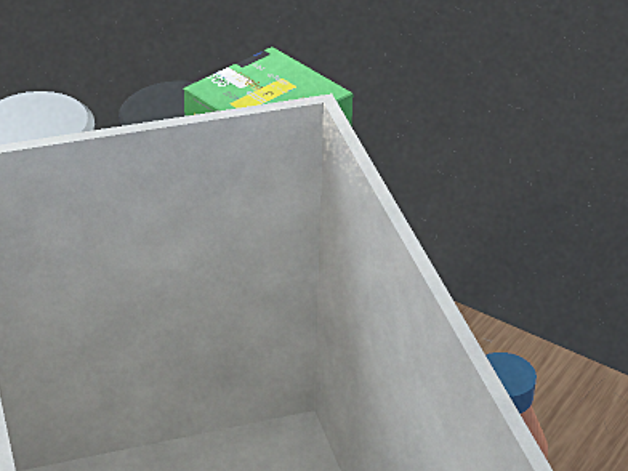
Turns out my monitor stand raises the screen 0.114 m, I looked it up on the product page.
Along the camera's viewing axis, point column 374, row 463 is 0.798 m out.
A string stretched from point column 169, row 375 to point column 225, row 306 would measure 0.054 m.
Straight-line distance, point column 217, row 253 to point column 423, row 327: 0.17 m.
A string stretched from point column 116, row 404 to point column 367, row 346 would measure 0.166 m.
